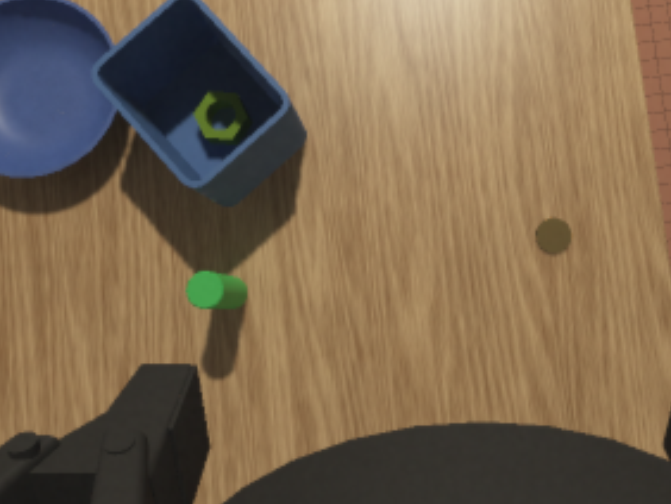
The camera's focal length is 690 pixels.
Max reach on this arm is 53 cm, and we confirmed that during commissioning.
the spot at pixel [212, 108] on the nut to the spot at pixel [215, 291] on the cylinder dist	14 cm
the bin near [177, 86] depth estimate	49.4 cm
